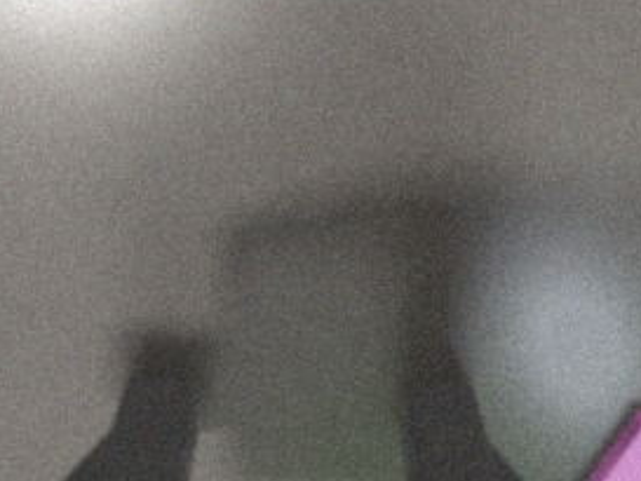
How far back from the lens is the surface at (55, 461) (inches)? 5.1
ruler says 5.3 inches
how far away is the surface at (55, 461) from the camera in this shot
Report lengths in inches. 5.3
